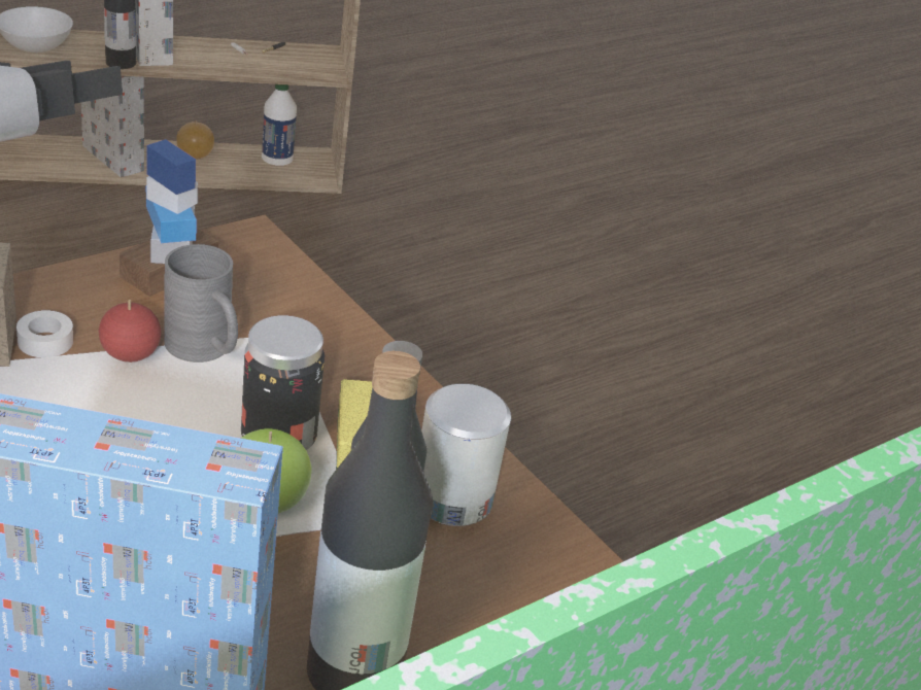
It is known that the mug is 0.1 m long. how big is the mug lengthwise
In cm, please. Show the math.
Actual size ≈ 10.0 cm, as given
So the length is 10.0 cm.
